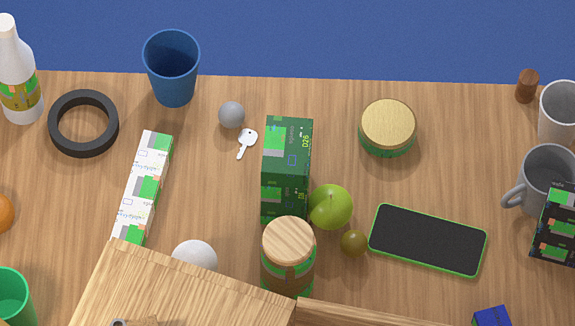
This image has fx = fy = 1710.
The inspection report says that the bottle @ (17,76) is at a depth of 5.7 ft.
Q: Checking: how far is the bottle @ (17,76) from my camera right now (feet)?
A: 5.7
